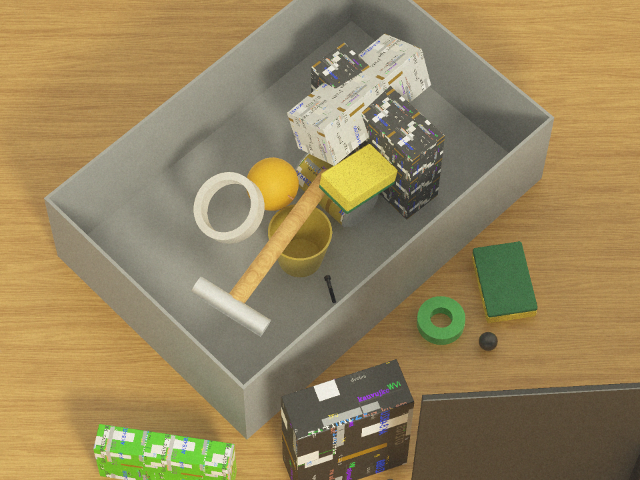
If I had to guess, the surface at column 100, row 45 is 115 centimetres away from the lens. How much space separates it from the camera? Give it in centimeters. ~301 centimetres.
